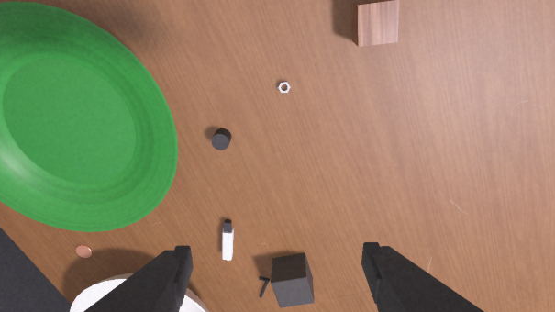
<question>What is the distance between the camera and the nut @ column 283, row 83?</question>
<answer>The depth at the nut @ column 283, row 83 is 312 mm.</answer>
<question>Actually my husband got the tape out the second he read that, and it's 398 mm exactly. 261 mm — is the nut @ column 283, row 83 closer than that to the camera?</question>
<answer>no</answer>
